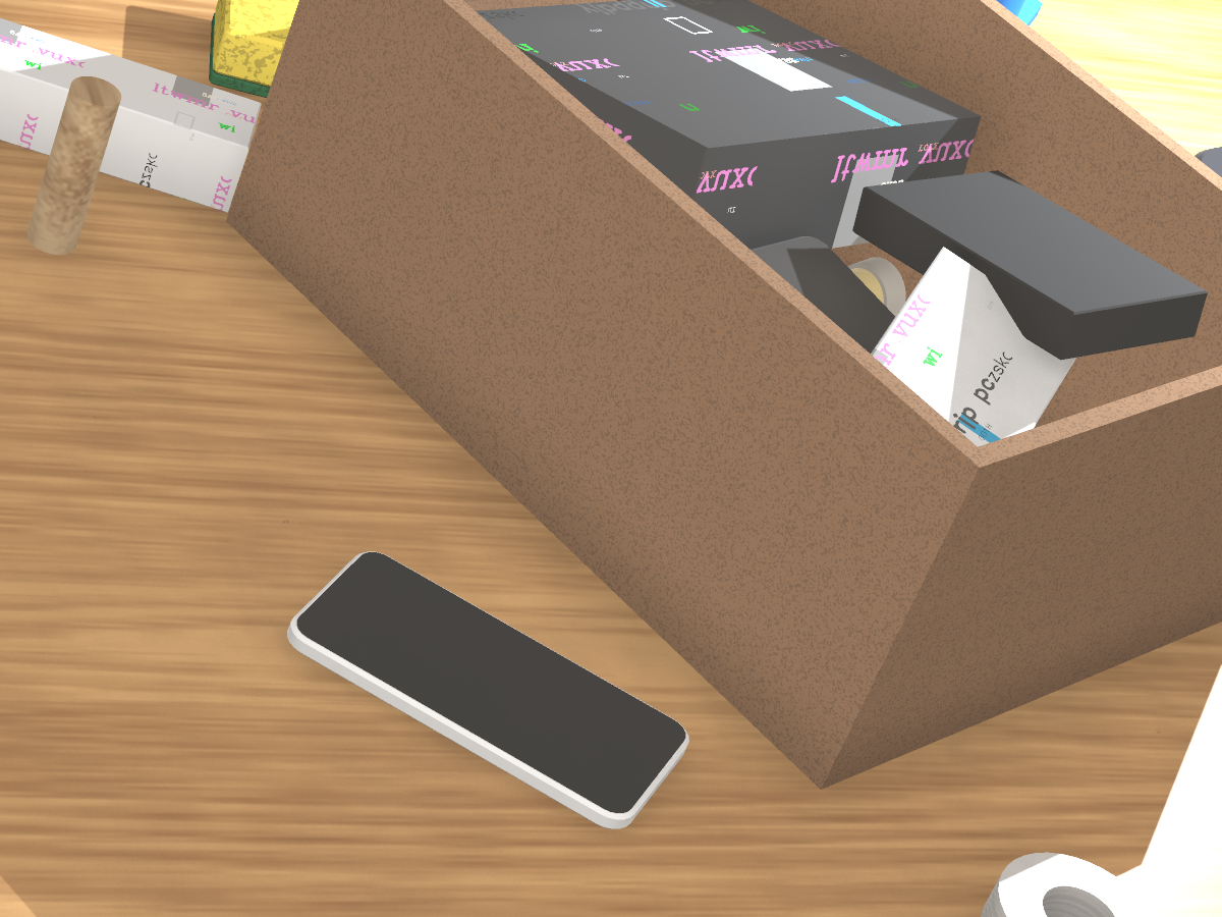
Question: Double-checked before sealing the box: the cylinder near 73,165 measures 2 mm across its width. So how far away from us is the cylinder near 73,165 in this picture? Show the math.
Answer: 2 mm can't be right, so I'll go by the picture.
True span: about 2.2 cm
Endpoints: (49, 158), (98, 173)
Apparent span = sqrt((98 - 49)^2 + (173 - 158)^2) = 51 px
Focal length: about 3720 px
Distance = focal length * true span / apparent span = 3720 * 2.2 / 51 = 160.5 cm
